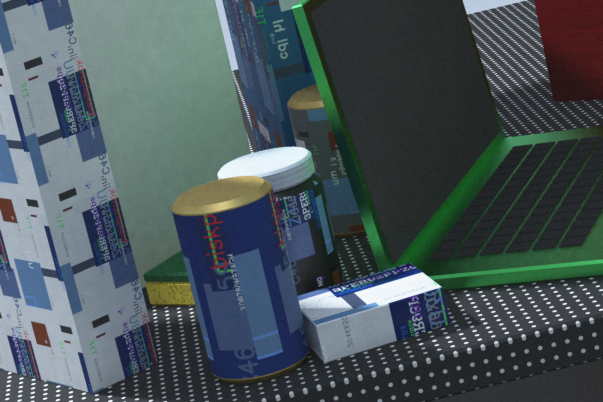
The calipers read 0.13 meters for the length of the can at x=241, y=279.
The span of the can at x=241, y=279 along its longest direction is 0.13 meters.
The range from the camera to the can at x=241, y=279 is 1.26 meters.
